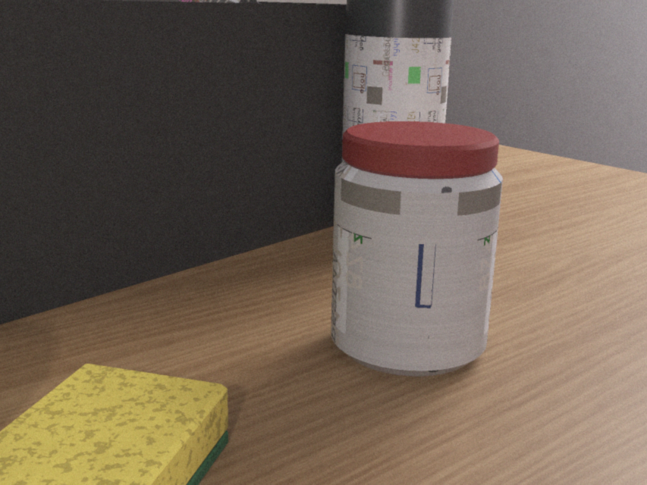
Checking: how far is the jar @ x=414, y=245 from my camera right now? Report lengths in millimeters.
It's 341 mm away.
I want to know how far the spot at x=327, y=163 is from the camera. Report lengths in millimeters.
Estimated at 585 mm.
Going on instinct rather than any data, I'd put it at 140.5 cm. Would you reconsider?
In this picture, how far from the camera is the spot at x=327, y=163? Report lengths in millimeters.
585 mm.
